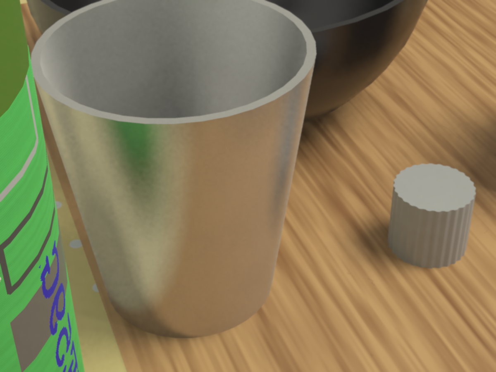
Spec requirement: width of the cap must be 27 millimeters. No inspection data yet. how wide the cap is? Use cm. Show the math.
Distance ≈ 35.1 cm
Endpoints: (390, 211), (471, 220)
Span in the image = sqrt((471 - 390)^2 + (220 - 211)^2) = 81 px
Focal length ≈ 910 px
Actual span = distance * span in the image / focal length = 35.1 * 81 / 910 = 3.1 cm
